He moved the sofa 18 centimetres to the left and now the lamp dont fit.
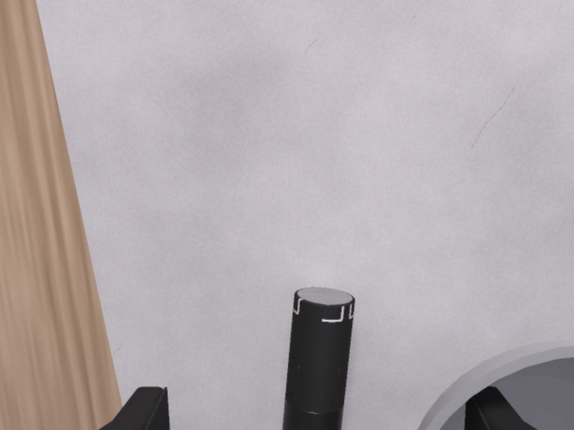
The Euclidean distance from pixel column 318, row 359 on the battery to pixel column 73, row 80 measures 11 centimetres.
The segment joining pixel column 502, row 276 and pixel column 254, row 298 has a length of 7.8 centimetres.
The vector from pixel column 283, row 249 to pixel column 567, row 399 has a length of 10.1 centimetres.
